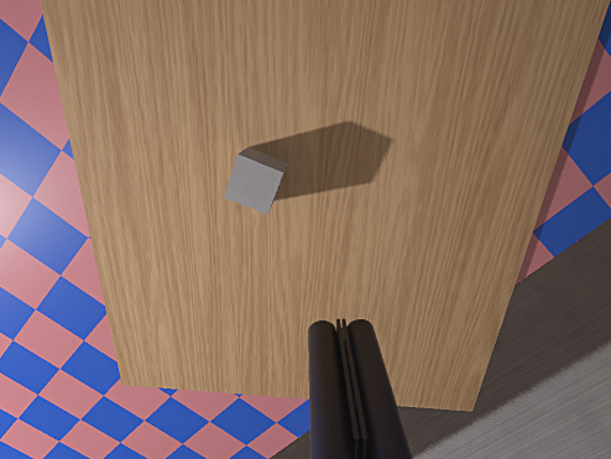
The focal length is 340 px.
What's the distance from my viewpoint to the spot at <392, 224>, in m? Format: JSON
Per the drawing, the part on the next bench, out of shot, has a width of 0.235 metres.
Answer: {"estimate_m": 0.201}
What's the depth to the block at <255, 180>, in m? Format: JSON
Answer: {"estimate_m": 0.17}
